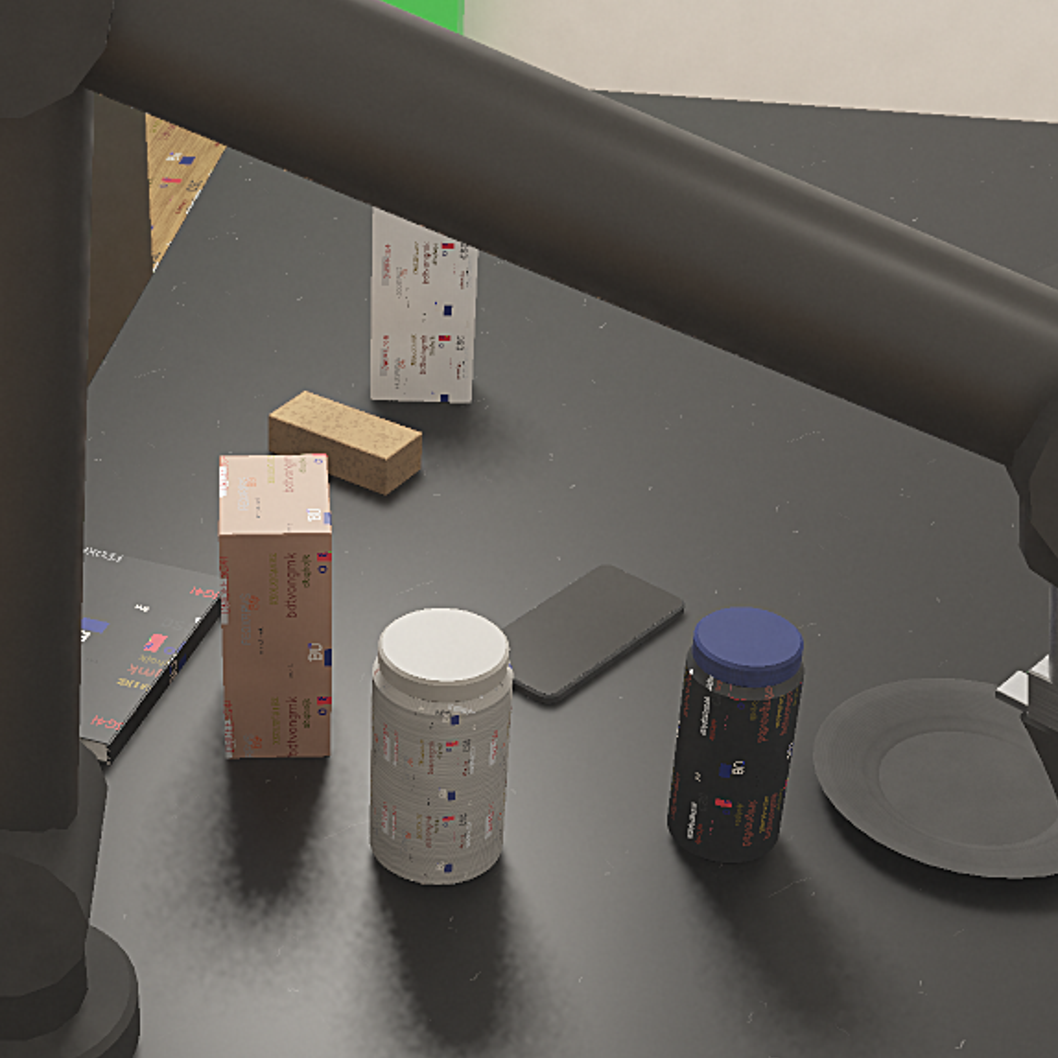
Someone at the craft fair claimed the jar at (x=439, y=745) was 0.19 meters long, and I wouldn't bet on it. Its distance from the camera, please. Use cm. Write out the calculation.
True size ≈ 16.0 cm
Opposite edges: (436, 884), (445, 609)
Size in the image = √((445 − 436)² + (884 − 609)²) = 275 px
Focal length ≈ 2200 px
Depth = focal length × true size / size in the image = 2200 × 16.0 / 275 = 128.0 cm
